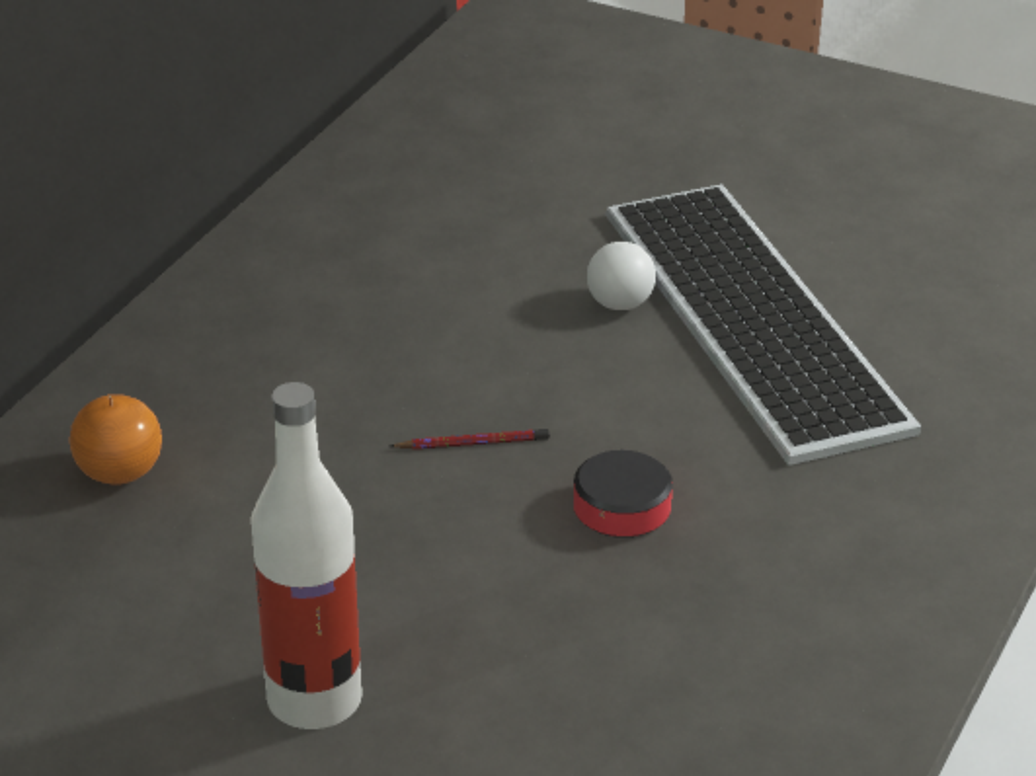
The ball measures 6 cm across.
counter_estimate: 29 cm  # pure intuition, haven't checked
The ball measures 6 cm across.
